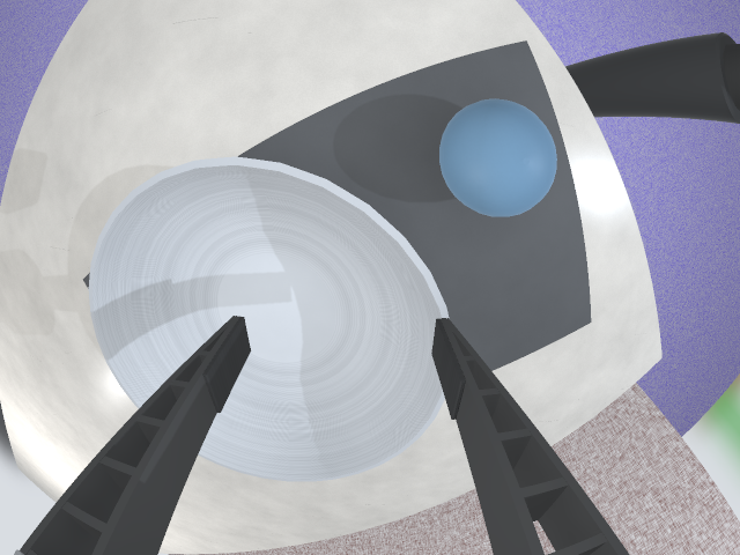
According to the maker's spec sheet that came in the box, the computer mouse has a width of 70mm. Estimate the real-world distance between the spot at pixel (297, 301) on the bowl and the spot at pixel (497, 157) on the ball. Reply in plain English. Just about 136mm.
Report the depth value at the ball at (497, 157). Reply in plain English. The camera is 108mm from the ball at (497, 157).
